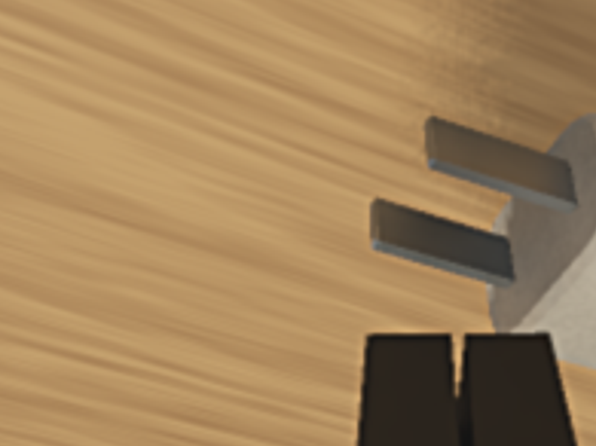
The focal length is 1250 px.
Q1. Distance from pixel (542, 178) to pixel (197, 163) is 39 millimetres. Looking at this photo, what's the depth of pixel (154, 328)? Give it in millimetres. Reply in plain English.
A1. 163 mm.

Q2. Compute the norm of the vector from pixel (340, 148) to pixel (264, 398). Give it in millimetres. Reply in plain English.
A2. Straight line: 49 mm.

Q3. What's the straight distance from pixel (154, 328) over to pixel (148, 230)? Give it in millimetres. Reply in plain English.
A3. Straight line: 19 mm.

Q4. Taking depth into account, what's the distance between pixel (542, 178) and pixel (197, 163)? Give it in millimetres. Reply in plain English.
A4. According to the information above, 39 mm.

